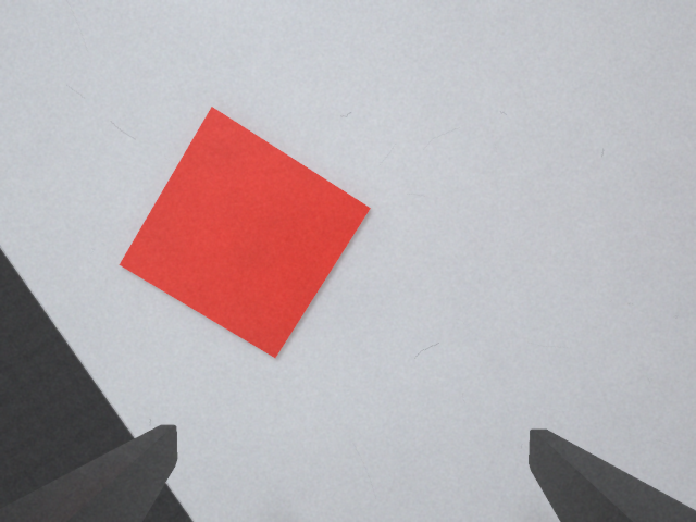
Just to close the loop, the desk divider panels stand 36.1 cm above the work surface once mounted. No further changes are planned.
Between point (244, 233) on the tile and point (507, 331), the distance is 12.1 cm.
